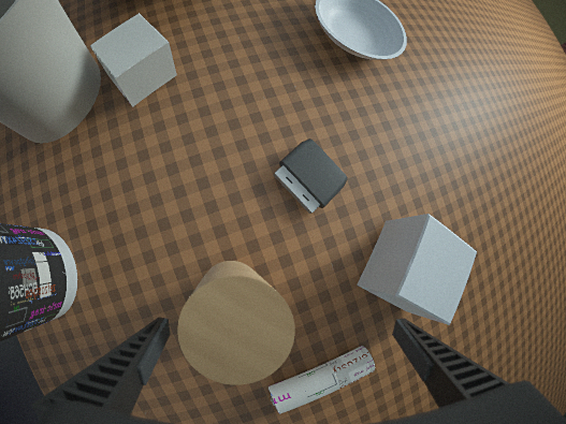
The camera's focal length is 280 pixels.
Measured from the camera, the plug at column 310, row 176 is 17.9 centimeters away.
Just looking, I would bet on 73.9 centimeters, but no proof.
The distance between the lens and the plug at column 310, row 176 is 17.9 centimeters.
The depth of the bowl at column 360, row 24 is 21.6 centimeters.
